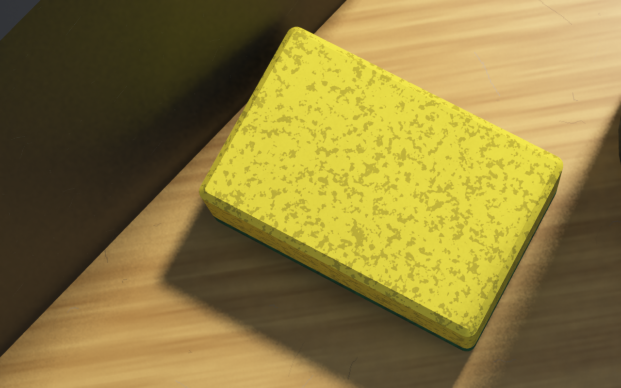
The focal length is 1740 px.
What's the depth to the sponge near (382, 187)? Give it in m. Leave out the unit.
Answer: 0.485
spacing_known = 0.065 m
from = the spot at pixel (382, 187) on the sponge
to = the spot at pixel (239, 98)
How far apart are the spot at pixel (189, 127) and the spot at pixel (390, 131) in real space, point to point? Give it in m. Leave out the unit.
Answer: 0.063
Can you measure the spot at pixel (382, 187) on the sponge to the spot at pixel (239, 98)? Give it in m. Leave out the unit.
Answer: 0.065
